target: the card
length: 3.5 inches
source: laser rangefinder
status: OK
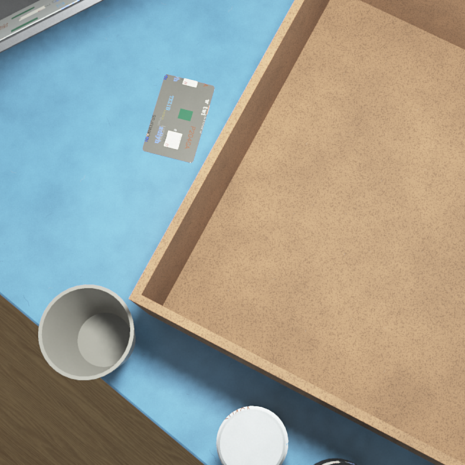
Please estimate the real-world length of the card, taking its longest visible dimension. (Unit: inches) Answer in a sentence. The overall length of the card works out to 3.5 inches.
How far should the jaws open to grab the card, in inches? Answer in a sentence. Width-wise, the card comes in at 2.2 inches.
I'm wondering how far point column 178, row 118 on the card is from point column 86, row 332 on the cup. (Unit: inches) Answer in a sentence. The vector from point column 86, row 332 on the cup to point column 178, row 118 on the card has a length of 9.6 inches.
